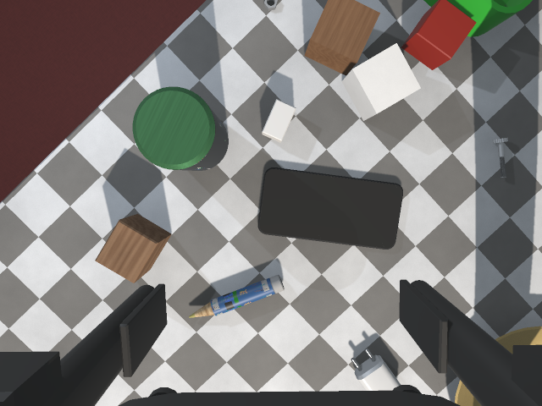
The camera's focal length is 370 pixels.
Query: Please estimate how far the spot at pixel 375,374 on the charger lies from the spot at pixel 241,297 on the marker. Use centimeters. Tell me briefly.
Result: Roughly 17.2 cm.
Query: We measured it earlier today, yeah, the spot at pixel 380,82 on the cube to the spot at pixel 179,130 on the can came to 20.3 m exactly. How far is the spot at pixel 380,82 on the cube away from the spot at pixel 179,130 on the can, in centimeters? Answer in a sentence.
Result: 20.3 m can't be right. It looks like about 20.3 cm.
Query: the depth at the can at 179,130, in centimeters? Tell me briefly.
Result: Estimated at 29.6 cm.
